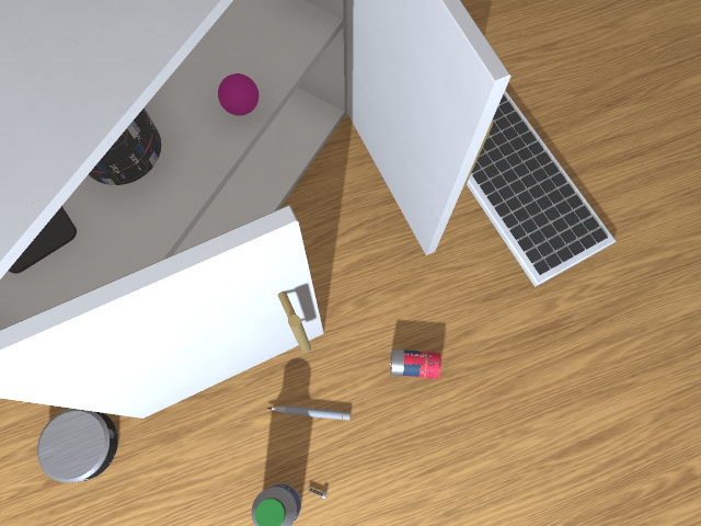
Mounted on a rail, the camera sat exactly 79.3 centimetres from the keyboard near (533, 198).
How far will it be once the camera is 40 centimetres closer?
That comes to 39.3 centimetres.
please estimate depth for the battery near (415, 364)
It's 70.3 centimetres away.
